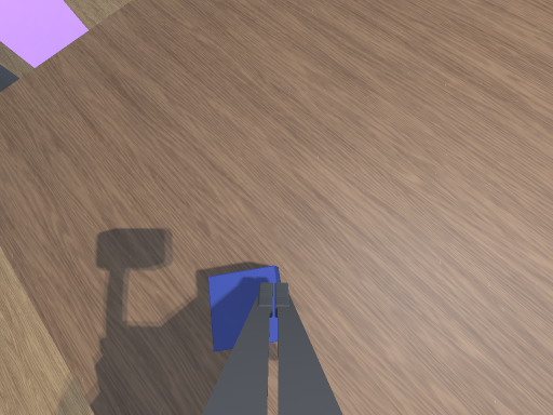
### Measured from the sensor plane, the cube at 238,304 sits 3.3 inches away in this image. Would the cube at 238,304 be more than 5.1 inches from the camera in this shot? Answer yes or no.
No.

